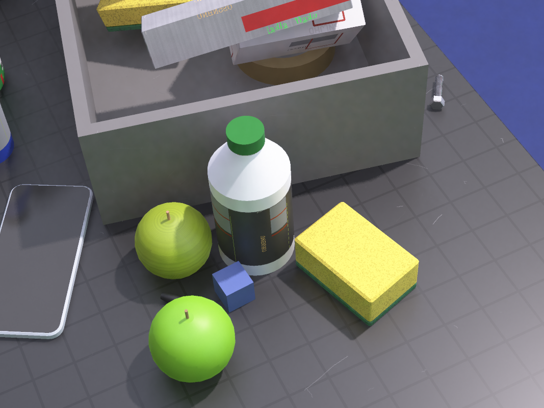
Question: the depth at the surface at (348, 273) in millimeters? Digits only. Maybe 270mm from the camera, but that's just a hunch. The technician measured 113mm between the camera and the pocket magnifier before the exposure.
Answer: 869

